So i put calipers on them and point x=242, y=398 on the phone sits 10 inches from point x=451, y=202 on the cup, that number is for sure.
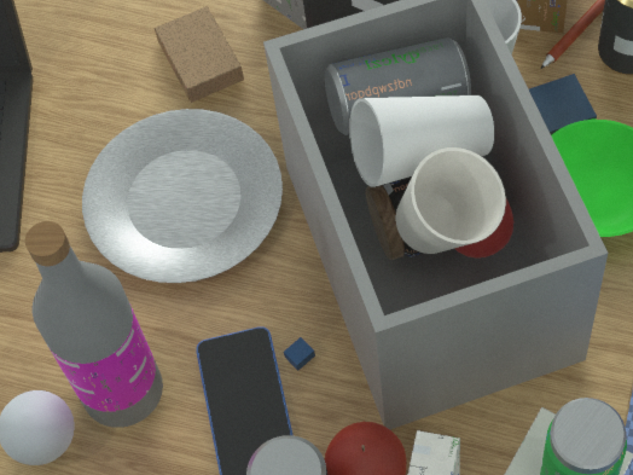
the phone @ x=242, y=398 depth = 51 inches
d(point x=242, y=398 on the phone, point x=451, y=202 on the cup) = 10 inches
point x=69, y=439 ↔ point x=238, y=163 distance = 12 inches
